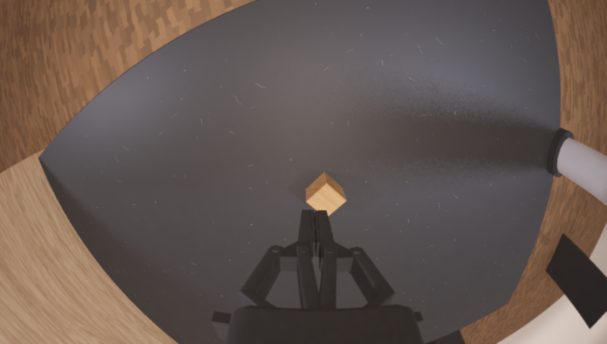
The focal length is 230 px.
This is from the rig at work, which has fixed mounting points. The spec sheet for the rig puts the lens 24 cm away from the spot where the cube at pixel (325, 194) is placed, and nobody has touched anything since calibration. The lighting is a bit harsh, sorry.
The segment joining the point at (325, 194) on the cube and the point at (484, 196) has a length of 25.5 cm.
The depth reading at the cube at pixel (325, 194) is 24 cm.
